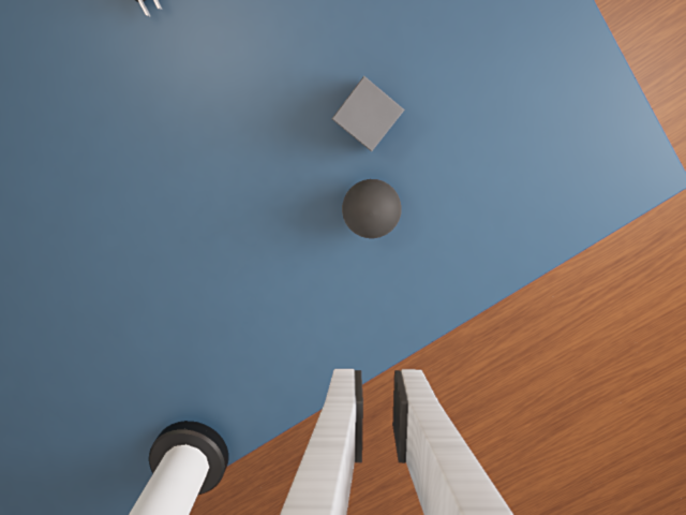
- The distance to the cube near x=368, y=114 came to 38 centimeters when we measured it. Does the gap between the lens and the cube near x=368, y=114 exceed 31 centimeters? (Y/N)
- Y
